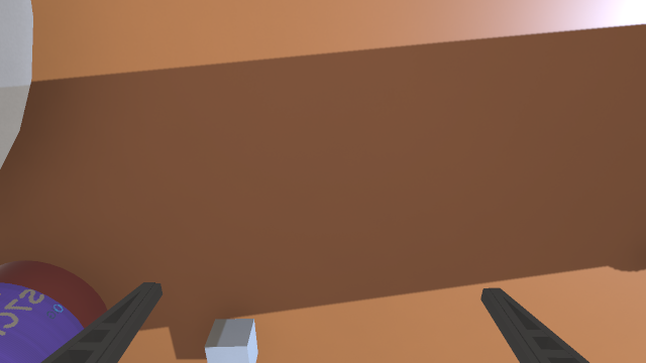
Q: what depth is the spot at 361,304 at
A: 0.16 metres, roughly.
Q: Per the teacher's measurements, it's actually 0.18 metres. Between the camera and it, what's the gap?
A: You said it's 0.18 metres.
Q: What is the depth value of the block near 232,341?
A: Depth: 0.171 metres.
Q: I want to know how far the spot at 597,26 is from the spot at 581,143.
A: 0.046 metres
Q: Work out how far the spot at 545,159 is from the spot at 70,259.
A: Straight line: 0.23 metres.
